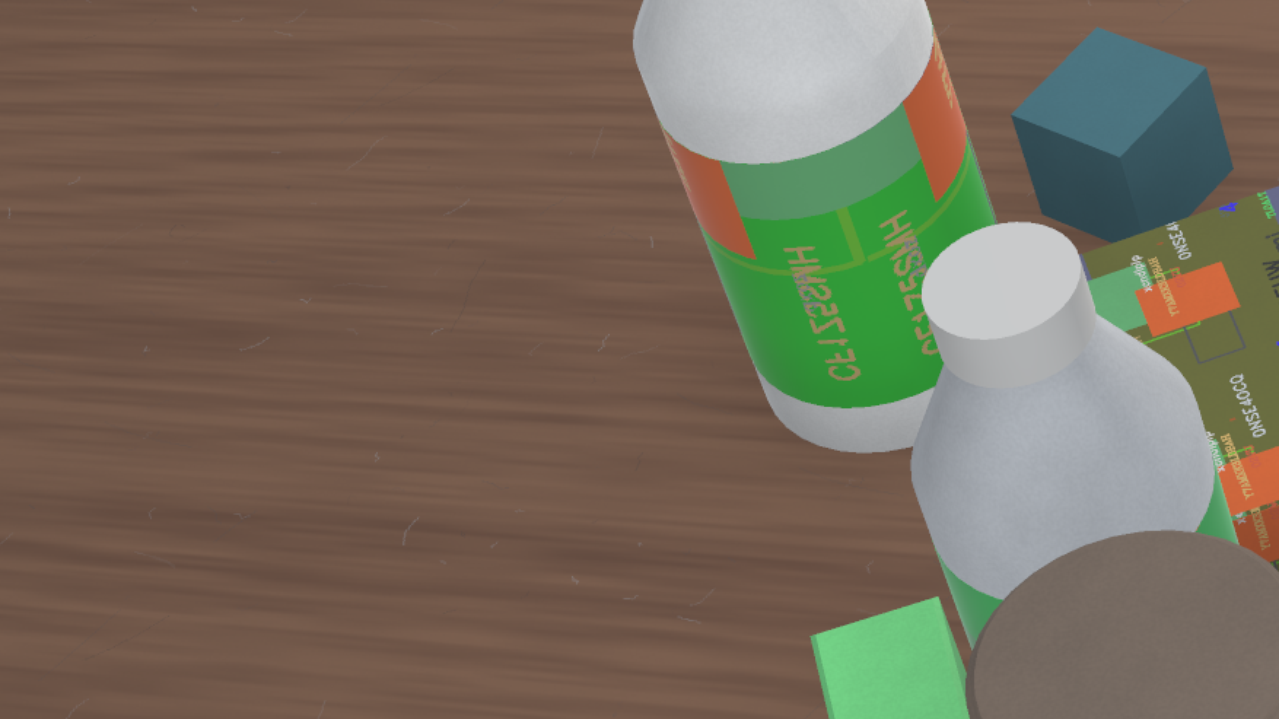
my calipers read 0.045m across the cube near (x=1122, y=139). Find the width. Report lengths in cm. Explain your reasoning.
Real span = 4.5 cm (as stated)
Answer: 4.5 cm
